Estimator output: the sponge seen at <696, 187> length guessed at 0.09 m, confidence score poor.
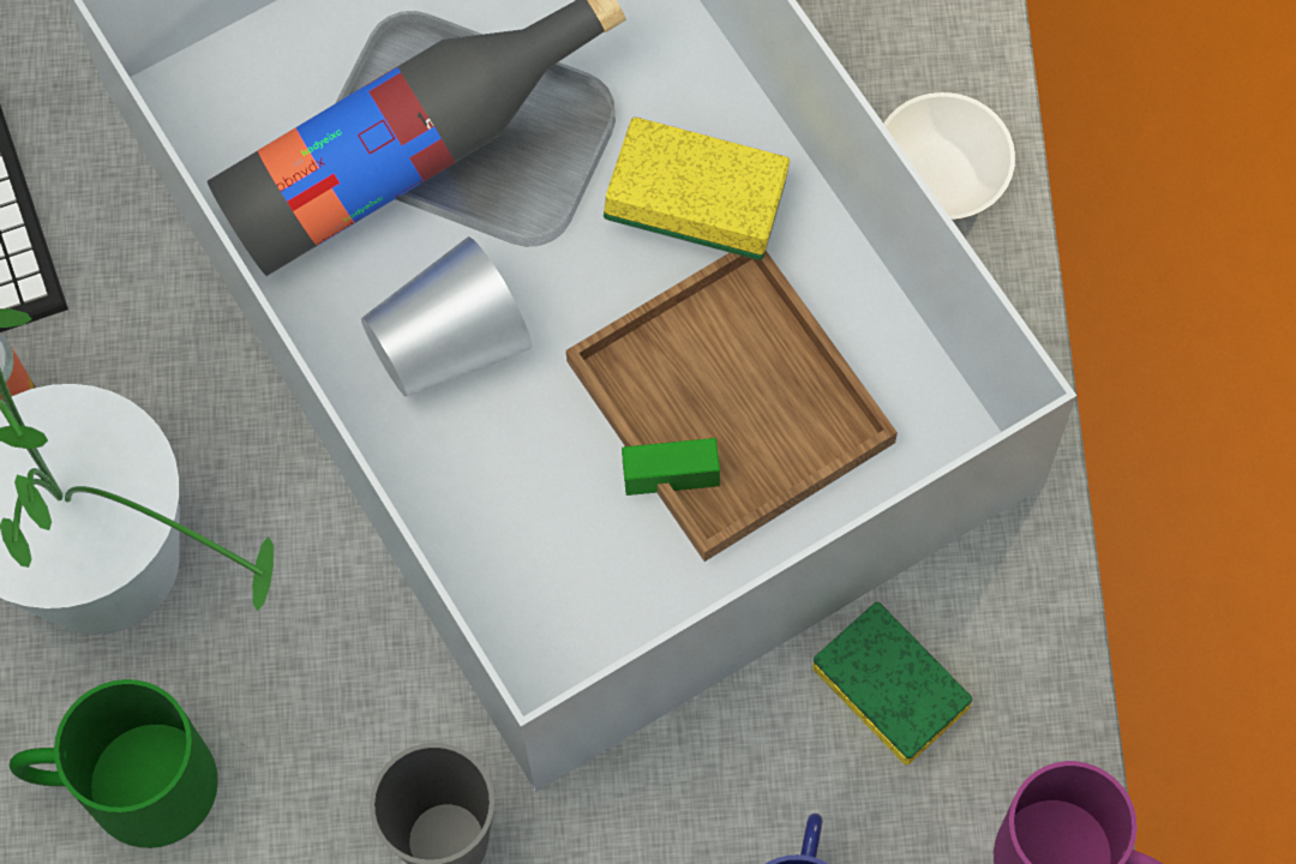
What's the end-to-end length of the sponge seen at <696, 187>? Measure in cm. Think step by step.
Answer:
Distance from the camera ≈ 192.8 cm
Edge pixels: (615, 166), (777, 209)
Apparent size = √((777 - 615)² + (209 - 166)²) = 168 px
Focal length ≈ 2820 px
Actual size = distance from the camera · apparent size / focal length = 192.8 · 168 / 2820 = 11.5 cm
